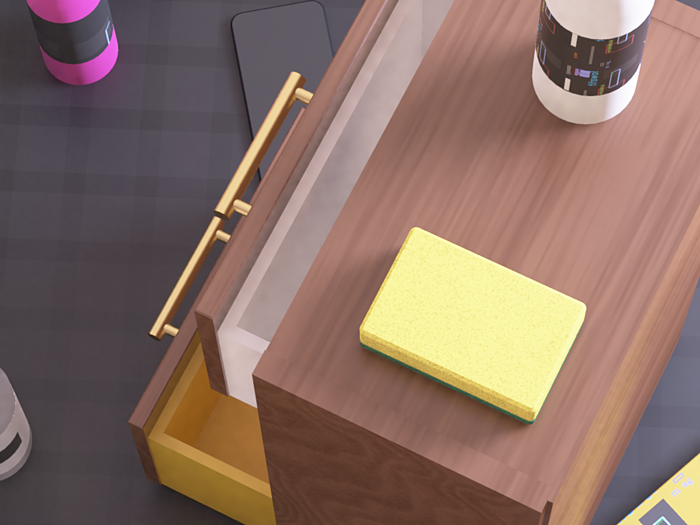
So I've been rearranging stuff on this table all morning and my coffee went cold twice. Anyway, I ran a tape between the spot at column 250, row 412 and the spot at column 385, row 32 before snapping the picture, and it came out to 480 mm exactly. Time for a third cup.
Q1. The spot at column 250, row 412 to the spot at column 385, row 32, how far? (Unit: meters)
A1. 0.48 m.

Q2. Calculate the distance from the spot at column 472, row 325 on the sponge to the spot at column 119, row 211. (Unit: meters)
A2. 0.67 m.

